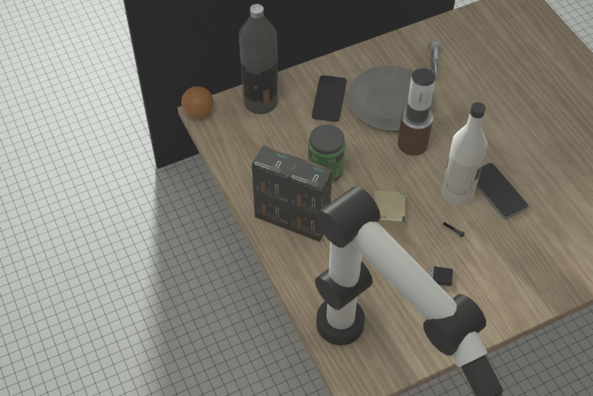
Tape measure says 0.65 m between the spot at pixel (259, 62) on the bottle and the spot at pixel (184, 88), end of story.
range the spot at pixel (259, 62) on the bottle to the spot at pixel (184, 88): 0.65 m.
